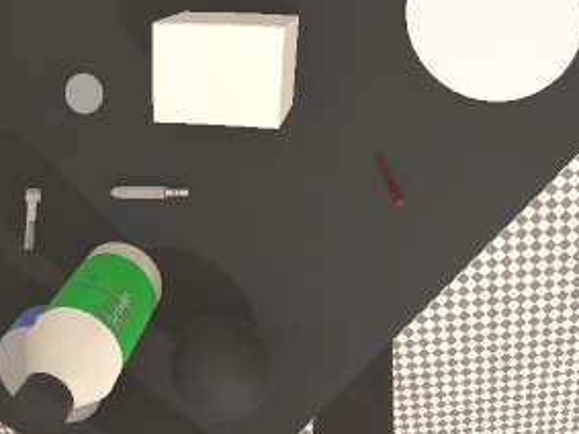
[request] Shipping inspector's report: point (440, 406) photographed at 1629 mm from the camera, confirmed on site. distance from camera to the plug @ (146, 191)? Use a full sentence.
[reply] The plug @ (146, 191) has a depth from the camera of 480 mm.
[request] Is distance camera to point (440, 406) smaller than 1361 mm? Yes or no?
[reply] No
